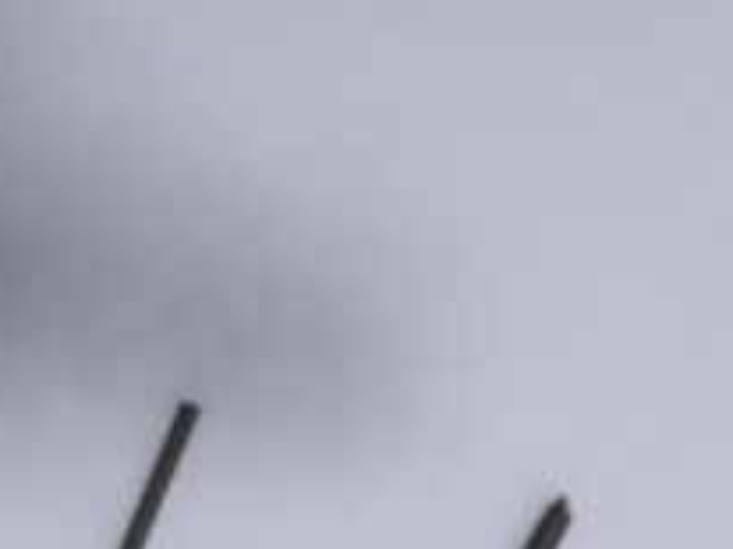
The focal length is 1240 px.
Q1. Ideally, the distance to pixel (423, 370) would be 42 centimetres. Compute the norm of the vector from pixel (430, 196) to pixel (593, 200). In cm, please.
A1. 4.3 cm.

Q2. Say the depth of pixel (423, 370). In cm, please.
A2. 32.8 cm.

